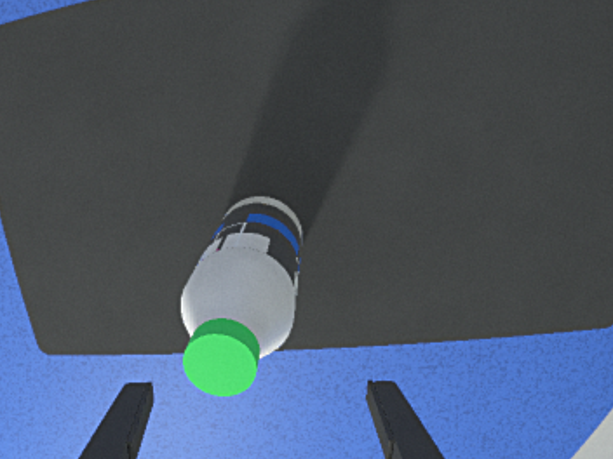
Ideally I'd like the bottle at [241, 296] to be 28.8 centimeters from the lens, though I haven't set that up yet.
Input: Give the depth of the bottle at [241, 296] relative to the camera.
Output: Approx. 22.6 centimeters.
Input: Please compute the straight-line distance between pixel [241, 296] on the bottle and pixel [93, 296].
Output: Approx. 19.4 centimeters.
